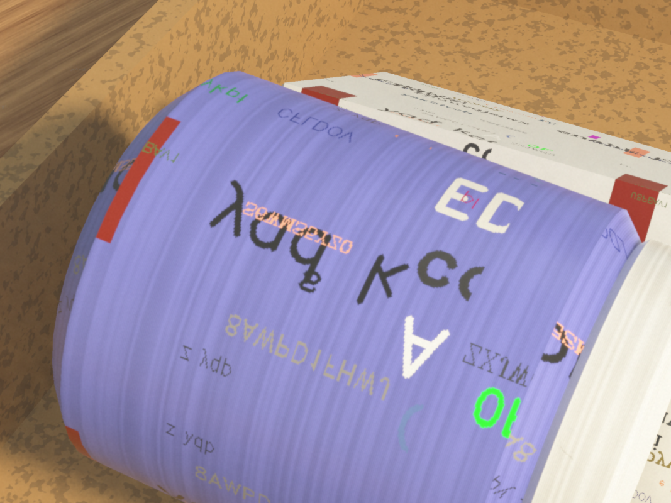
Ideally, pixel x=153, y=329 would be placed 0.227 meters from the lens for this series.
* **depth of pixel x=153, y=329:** 0.261 meters
